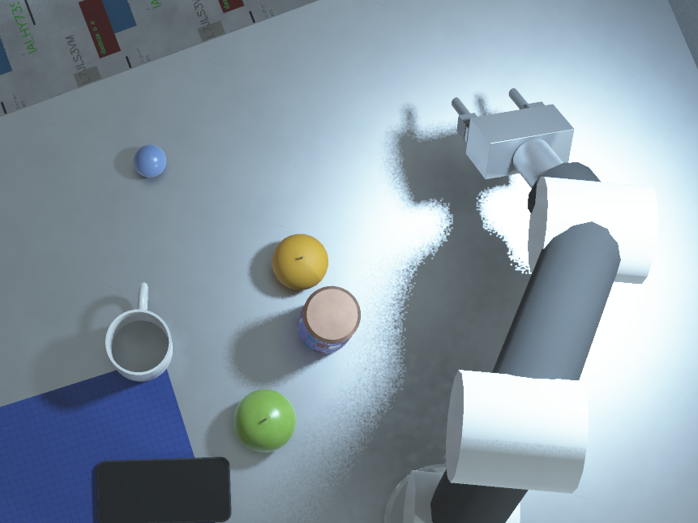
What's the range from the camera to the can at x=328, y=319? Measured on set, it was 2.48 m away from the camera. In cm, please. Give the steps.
Distance ~ 248.0 cm (given)
Answer: 248.0 cm
